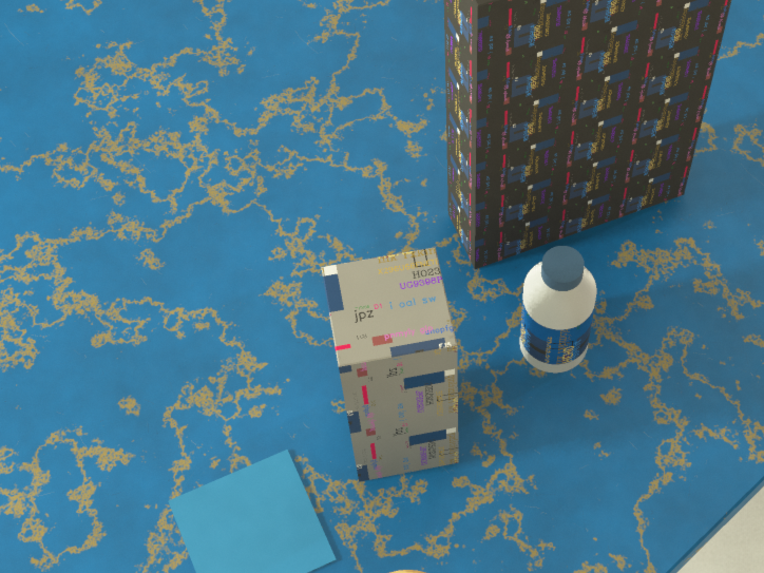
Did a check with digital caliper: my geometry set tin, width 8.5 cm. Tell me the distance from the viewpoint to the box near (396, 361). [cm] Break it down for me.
Actual span ≈ 7.4 cm
Edges: (339, 374), (456, 353)
Apparent span = √((456 - 339)² + (374 - 353)²) = 119 px
Focal length ≈ 1440 px
Depth = focal length · actual span / apparent span = 1440 · 7.4 / 119 = 89.5 cm
